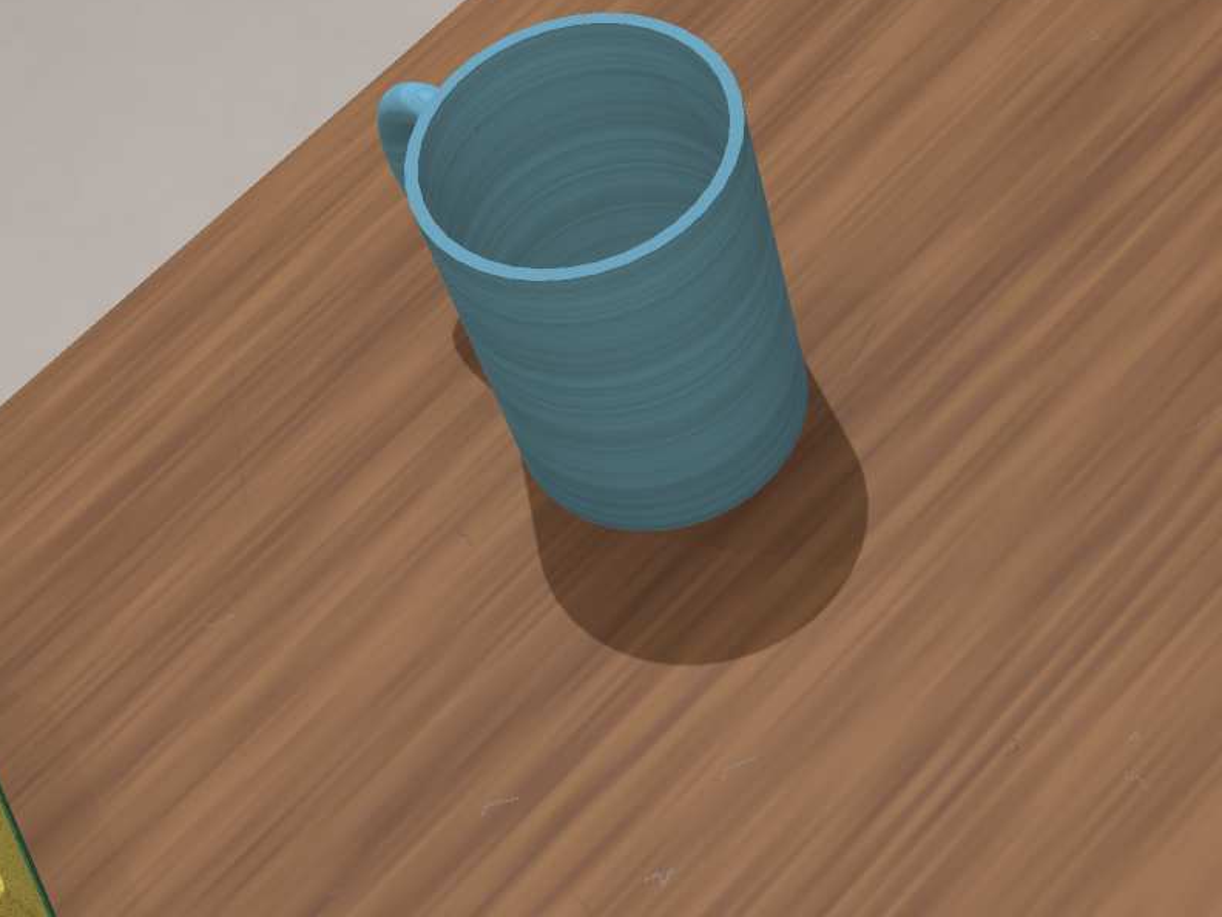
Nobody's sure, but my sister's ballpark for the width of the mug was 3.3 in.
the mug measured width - 2.8 in
